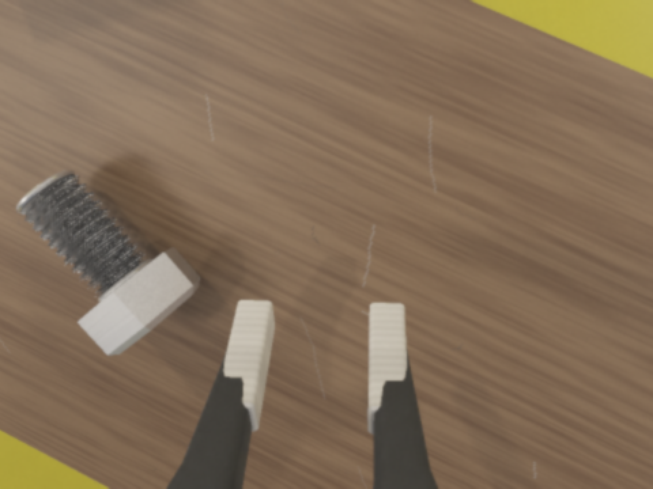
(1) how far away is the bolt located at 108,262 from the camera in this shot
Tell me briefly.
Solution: About 18 centimetres from the camera.
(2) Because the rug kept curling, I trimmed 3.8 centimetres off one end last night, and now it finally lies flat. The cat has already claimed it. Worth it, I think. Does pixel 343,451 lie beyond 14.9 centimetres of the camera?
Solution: yes
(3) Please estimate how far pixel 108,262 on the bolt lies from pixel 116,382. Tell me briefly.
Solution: Somewhere around 6.8 centimetres.
